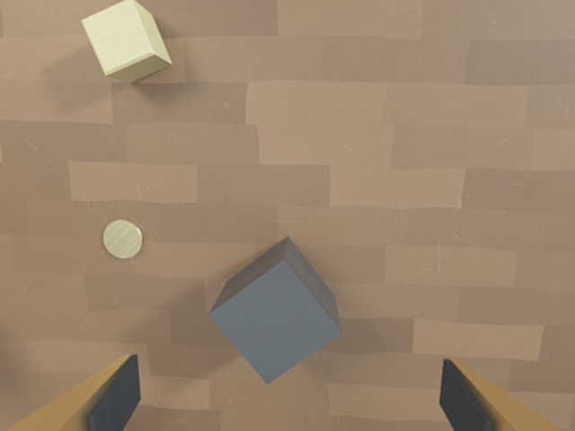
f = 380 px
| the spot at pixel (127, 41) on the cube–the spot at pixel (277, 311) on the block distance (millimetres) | 148 |
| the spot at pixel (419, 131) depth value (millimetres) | 211 |
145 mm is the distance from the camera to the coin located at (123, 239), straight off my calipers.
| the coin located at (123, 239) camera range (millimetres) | 145 |
